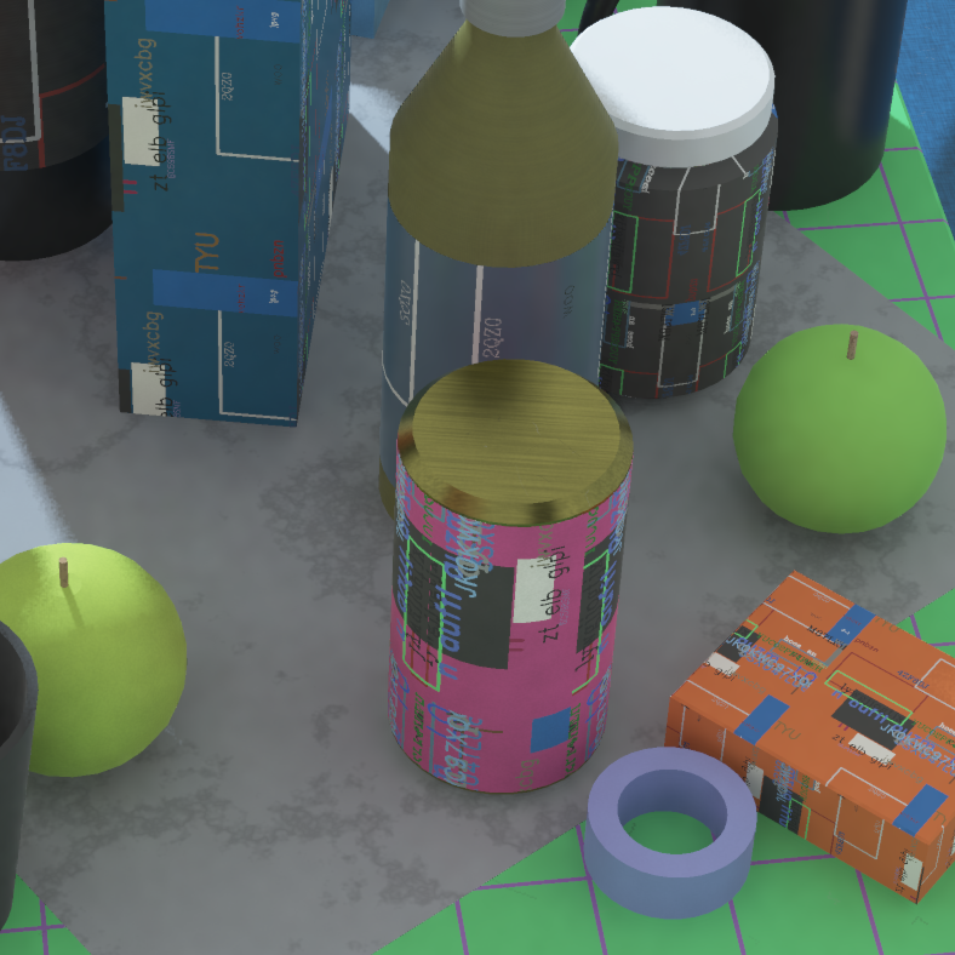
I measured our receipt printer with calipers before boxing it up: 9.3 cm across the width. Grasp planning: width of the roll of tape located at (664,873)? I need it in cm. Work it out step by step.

Distance from the camera ≈ 104.8 cm
Edge pixels: (585, 823), (753, 842)
Span in pixels = √((753 - 585)² + (842 - 823)²) = 169 px
Focal length ≈ 3640 px
Real span = distance from the camera · span in pixels / focal length = 104.8 · 169 / 3640 = 4.9 cm
